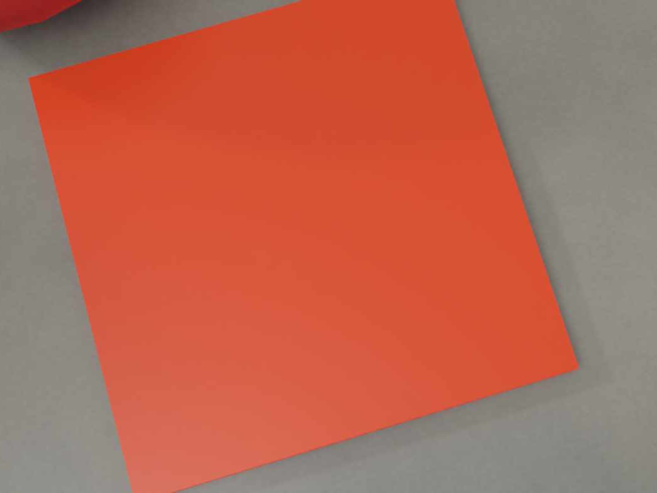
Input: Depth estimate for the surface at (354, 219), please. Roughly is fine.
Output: 0.21 metres
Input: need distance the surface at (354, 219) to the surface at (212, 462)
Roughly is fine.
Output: 0.05 metres
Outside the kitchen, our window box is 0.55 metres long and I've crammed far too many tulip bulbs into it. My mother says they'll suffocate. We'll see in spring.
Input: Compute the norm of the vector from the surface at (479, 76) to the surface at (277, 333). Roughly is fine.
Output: 0.07 metres
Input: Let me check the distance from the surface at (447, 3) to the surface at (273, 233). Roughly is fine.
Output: 0.06 metres
